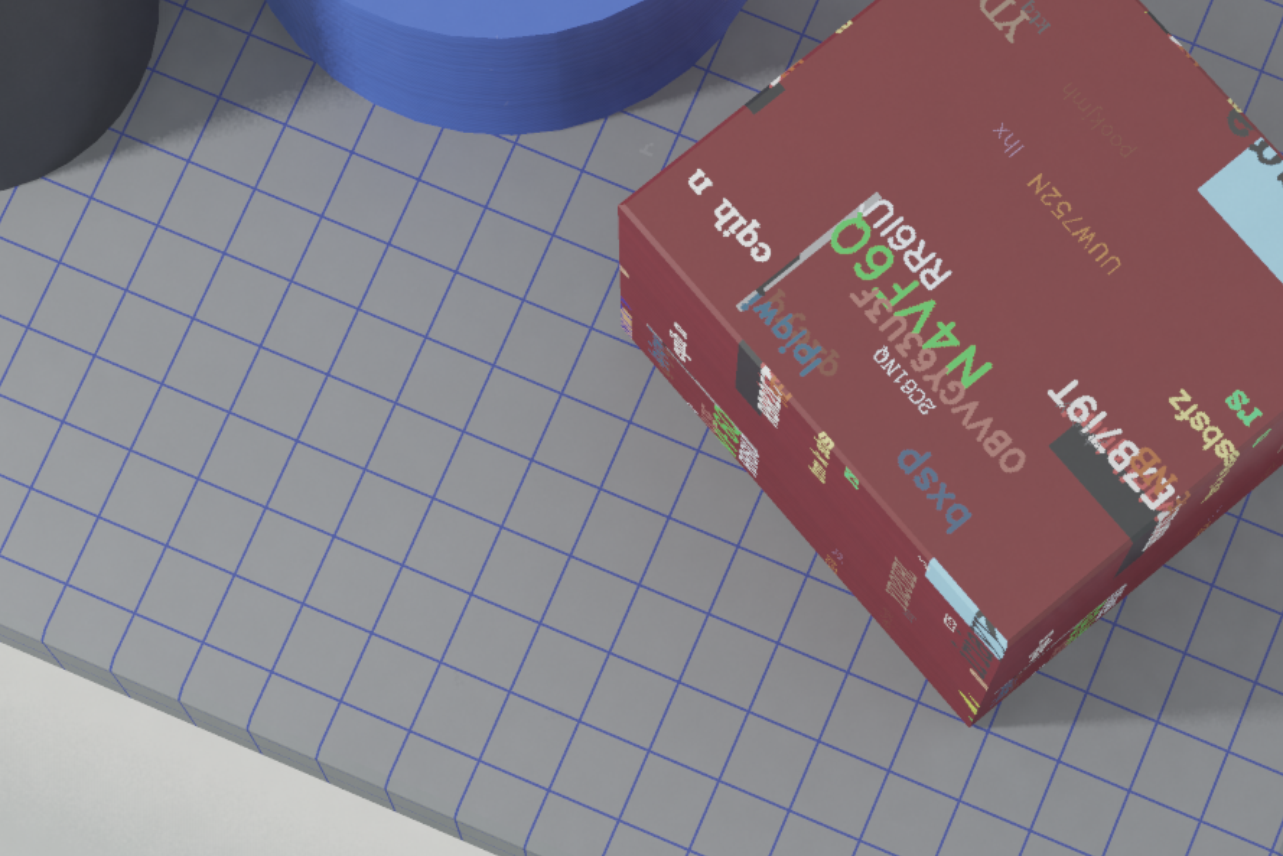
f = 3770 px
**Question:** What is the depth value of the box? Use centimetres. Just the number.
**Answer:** 57.6

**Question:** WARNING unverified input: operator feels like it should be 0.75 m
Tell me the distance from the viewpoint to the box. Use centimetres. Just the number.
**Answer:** 57.6

